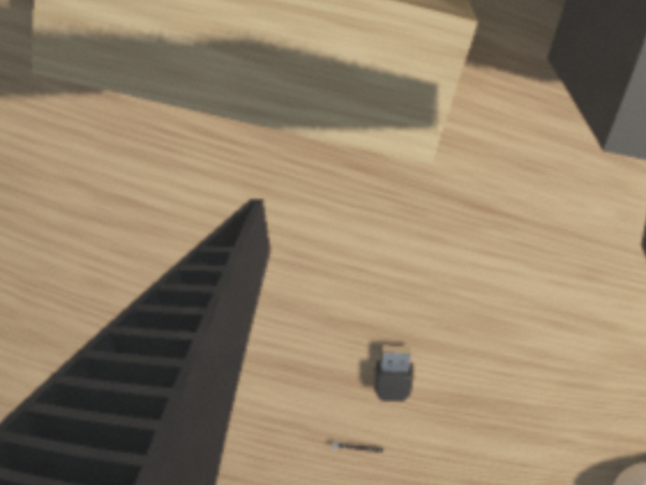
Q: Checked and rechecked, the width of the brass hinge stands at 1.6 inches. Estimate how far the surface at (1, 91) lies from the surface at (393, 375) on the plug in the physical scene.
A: Around 7.8 inches.
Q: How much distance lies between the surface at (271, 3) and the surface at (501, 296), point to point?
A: About 6.1 inches apart.
